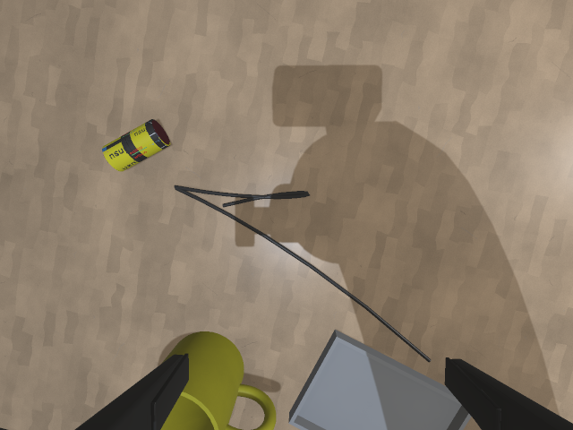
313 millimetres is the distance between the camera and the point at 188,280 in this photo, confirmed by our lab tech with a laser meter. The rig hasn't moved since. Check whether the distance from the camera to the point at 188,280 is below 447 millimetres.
Yep.

